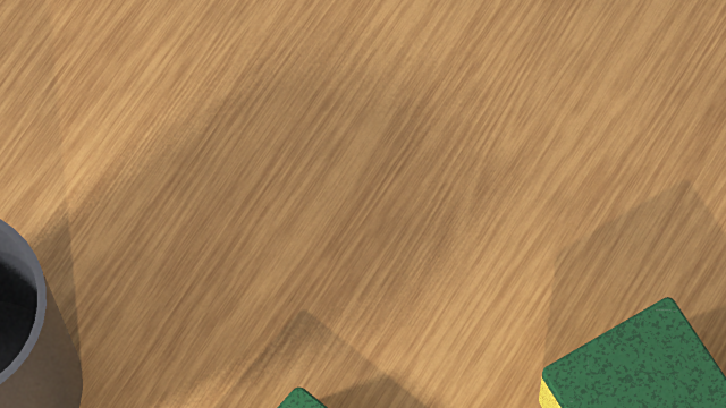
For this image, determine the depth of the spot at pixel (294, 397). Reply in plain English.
Estimated at 36.3 inches.
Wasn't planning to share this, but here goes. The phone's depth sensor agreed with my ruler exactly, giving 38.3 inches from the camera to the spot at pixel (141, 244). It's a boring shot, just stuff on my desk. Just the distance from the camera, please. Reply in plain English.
38.3 inches.
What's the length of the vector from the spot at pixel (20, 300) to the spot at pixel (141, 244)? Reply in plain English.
Straight line: 2 inches.
